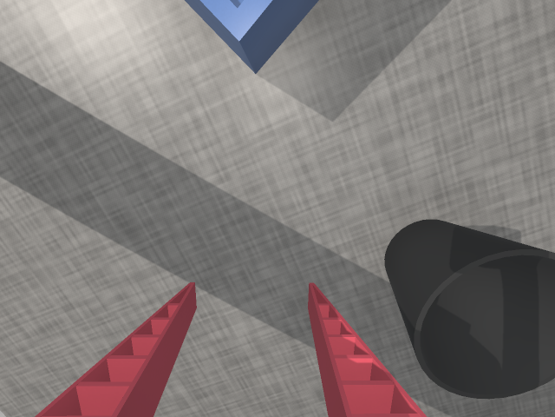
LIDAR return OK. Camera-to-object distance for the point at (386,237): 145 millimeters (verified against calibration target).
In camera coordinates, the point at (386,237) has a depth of 145 millimeters.
